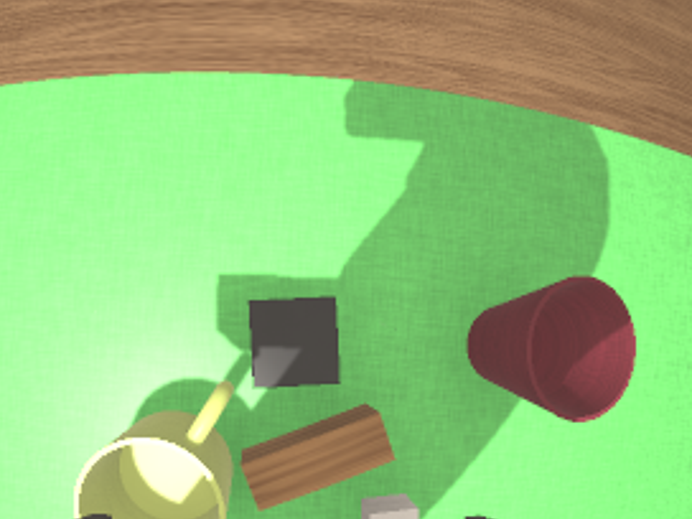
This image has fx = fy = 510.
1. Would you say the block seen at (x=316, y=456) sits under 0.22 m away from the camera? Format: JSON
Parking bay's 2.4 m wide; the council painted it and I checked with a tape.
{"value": false}
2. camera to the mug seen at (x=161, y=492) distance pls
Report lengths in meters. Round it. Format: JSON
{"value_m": 0.3}
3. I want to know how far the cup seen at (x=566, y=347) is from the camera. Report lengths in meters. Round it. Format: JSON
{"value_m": 0.33}
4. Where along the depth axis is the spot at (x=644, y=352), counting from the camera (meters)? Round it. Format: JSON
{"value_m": 0.39}
